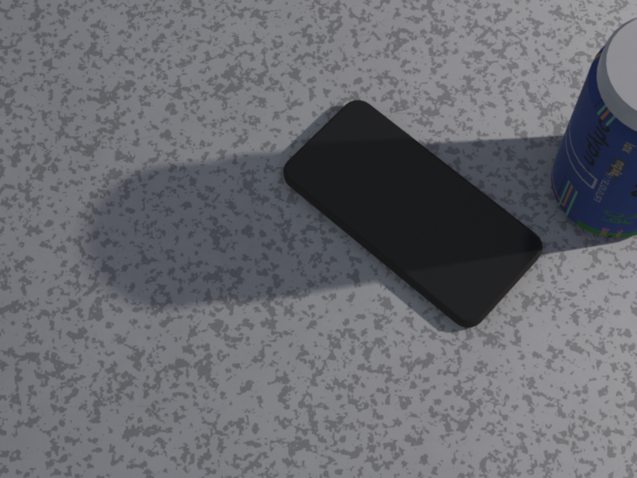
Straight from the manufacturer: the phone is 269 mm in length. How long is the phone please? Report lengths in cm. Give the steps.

Physical span: about 26.9 cm (given)
Answer: 26.9 cm
